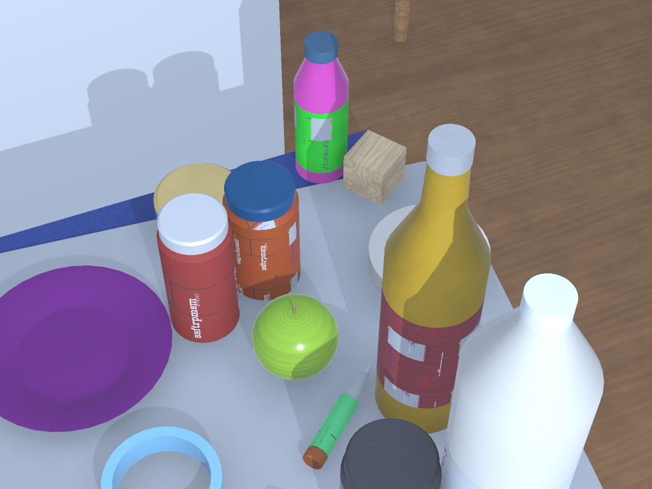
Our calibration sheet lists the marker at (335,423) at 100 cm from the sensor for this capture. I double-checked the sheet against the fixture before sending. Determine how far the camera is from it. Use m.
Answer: 1 m.
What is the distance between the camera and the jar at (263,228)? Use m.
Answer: 1.02 m.
